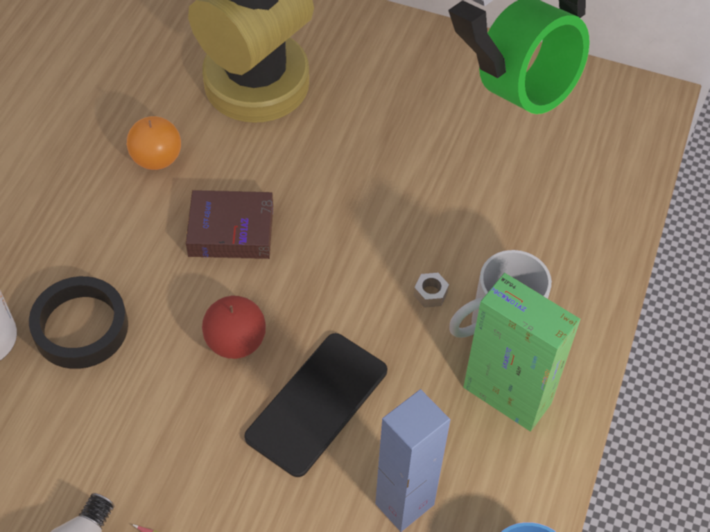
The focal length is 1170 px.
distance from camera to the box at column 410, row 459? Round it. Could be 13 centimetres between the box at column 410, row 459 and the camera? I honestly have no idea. It's roughly 98 centimetres from the lens.
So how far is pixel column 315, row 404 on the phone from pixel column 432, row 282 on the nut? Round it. 19 centimetres
